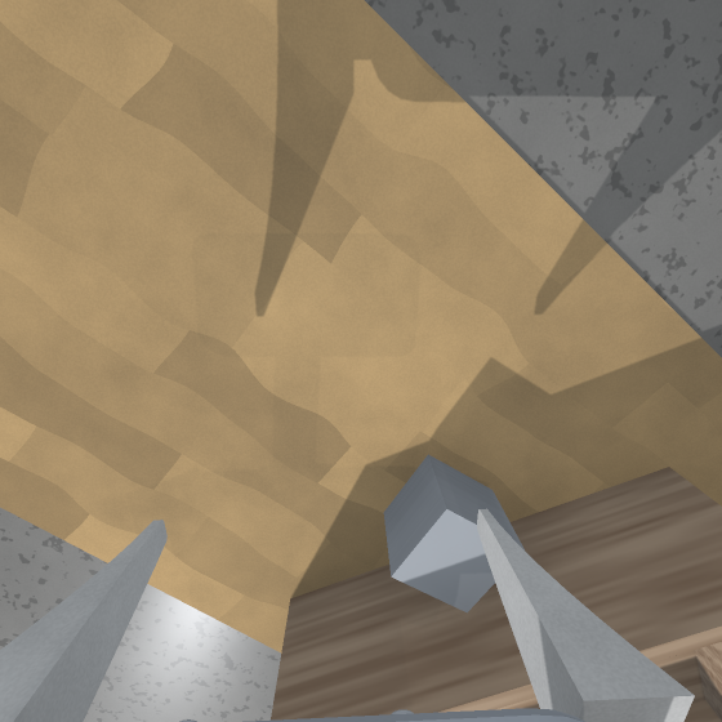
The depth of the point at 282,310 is 15.6 cm.
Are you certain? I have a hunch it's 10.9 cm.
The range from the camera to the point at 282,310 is 15.6 cm.
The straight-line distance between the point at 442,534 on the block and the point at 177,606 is 15.1 cm.
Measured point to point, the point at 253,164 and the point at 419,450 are 13.1 cm apart.
